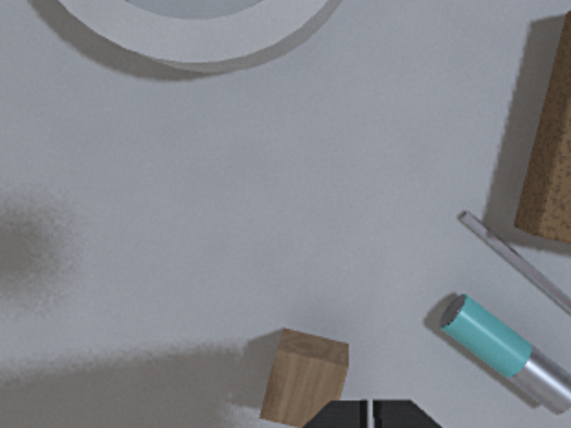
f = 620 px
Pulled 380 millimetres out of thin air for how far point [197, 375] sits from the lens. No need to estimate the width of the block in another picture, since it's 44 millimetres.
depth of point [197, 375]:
217 millimetres
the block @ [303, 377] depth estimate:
190 millimetres
